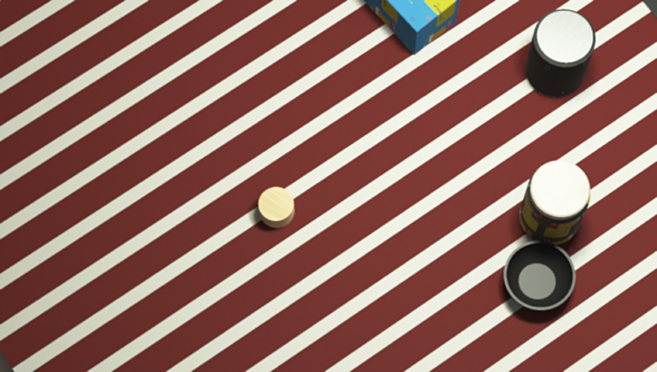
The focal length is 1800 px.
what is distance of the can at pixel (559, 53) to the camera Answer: 2.12 meters
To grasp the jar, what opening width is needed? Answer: 0.07 meters
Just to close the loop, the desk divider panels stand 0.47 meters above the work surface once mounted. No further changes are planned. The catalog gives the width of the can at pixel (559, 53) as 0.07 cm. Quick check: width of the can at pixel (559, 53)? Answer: Roughly 0.07 meters. The 0.07 cm figure must have the wrong number or unit.
